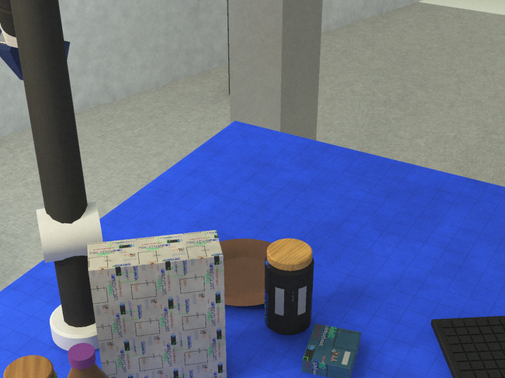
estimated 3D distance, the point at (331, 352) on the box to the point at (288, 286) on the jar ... 0.115 meters
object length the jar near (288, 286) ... 0.15 meters
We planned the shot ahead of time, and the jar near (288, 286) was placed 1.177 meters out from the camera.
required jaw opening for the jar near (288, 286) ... 0.072 meters
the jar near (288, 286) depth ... 1.177 meters
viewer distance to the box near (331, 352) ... 1.164 meters
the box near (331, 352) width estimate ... 0.072 meters
